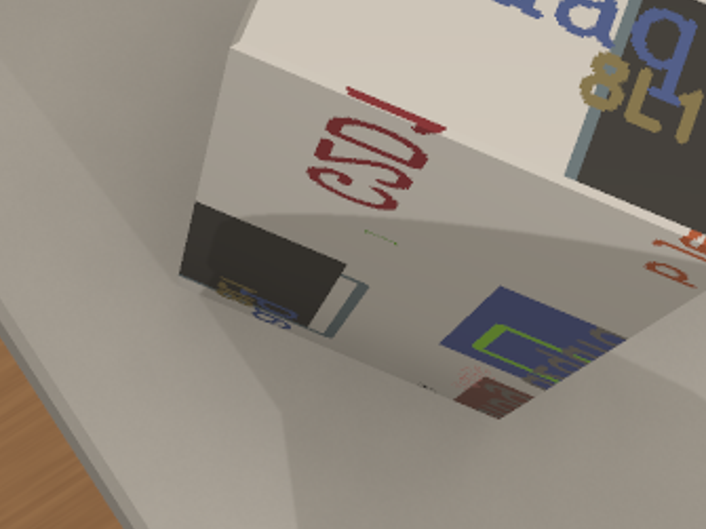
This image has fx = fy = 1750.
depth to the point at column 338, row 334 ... 0.297 metres
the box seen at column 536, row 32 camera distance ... 0.196 metres
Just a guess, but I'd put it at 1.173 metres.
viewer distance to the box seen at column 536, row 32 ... 0.196 metres
